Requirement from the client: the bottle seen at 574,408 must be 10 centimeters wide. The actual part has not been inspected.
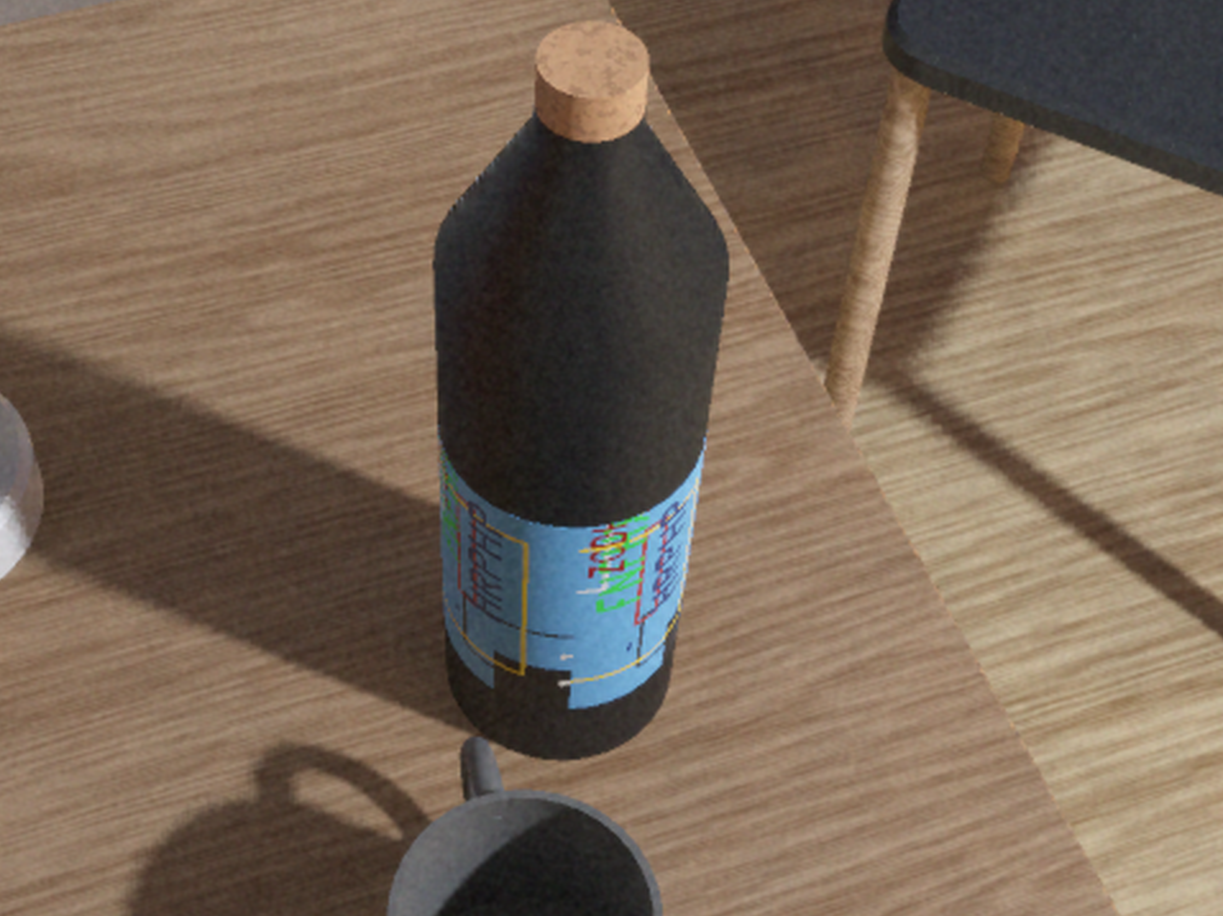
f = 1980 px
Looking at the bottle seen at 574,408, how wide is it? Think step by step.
Depth ≈ 60.3 cm
Edge pixels: (438, 390), (712, 390)
Apparent size = 712 − 438 = 274 px
Real size = depth × apparent size / focal length = 60.3 × 274 / 1980 = 8.3 cm
